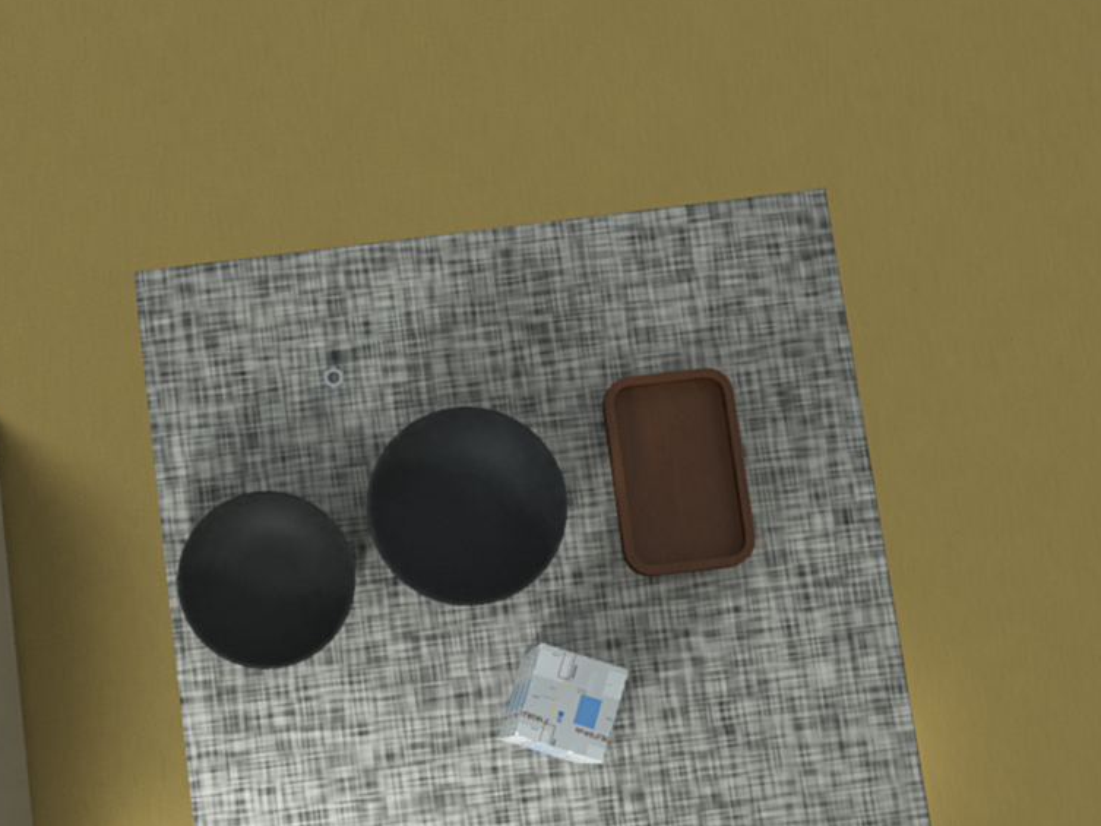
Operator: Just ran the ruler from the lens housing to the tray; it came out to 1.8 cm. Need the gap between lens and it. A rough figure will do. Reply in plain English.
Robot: I think there's been a mix-up: it looks like 1.8 m, not 1.8 cm.
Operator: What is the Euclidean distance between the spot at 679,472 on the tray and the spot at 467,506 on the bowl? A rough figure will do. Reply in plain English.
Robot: Straight line: 0.2 m.
